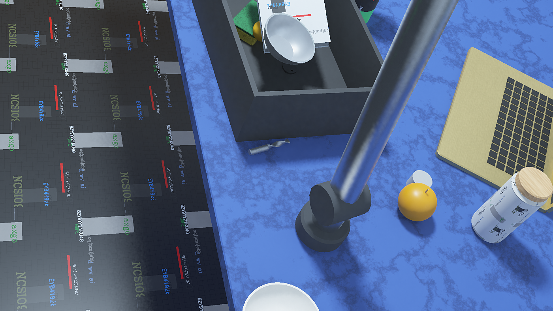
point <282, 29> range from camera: 118.3 cm
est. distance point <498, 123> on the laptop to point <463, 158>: 14.2 cm
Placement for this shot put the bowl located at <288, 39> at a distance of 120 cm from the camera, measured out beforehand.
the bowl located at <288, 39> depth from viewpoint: 120 cm
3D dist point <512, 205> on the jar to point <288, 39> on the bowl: 47 cm
